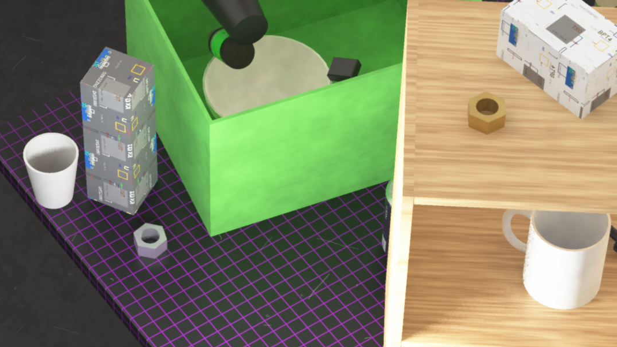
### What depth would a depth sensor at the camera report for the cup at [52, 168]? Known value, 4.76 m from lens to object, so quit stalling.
The camera is separated from the cup at [52, 168] by 4.76 m.

